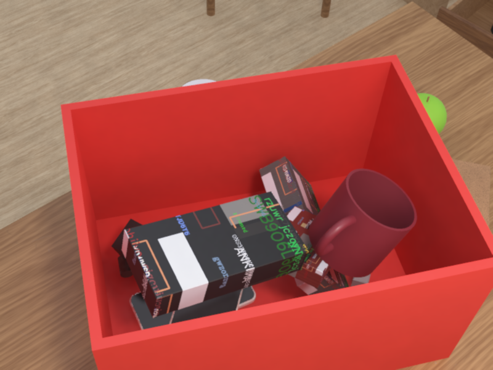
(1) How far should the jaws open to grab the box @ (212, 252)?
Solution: 9.1 cm
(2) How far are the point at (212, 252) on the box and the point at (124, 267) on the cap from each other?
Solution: 22.4 cm
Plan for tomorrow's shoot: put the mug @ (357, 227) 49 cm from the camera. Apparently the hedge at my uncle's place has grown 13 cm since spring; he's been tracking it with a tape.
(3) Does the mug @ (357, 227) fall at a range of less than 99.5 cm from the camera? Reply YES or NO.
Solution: YES
